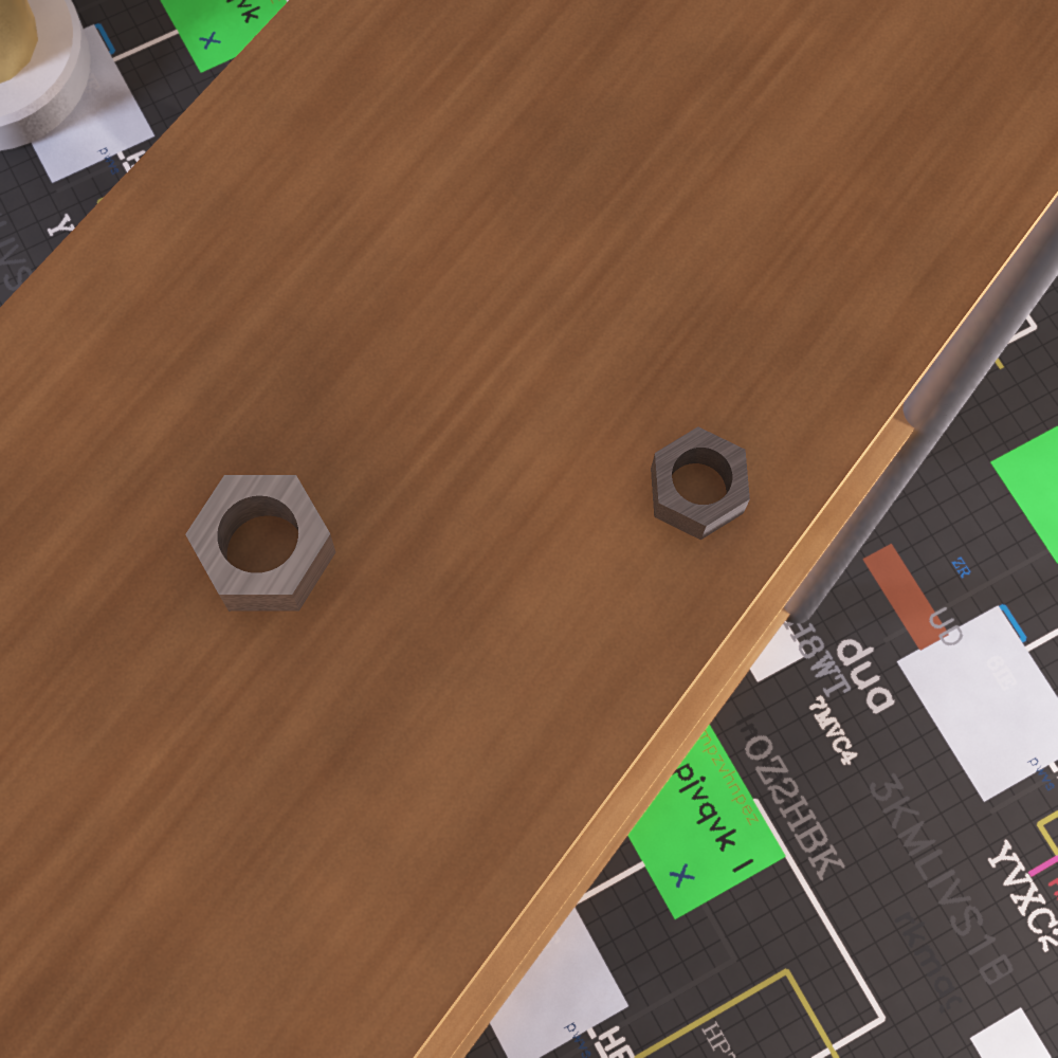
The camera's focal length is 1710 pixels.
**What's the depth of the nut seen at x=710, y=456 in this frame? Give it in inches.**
14.4 inches

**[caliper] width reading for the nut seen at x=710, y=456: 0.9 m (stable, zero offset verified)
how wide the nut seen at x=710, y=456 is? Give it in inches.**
0.9 m can't be right. It looks like about 0.9 inches.

